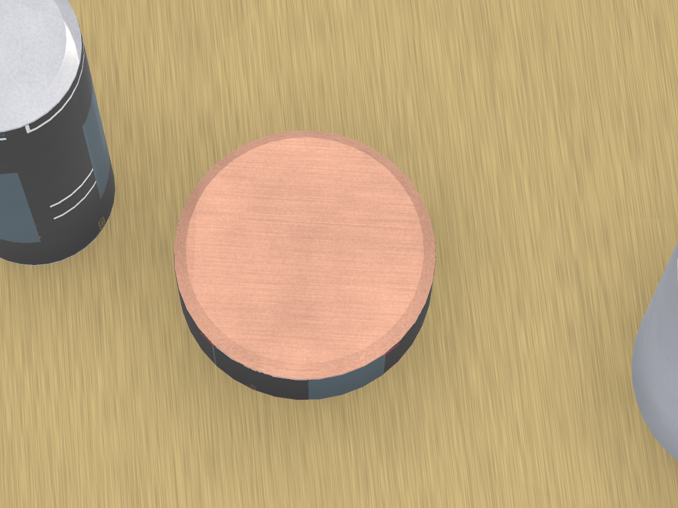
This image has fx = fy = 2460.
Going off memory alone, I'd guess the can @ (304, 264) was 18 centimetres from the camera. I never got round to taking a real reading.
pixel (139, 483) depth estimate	80.7 centimetres.
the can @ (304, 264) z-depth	79.3 centimetres.
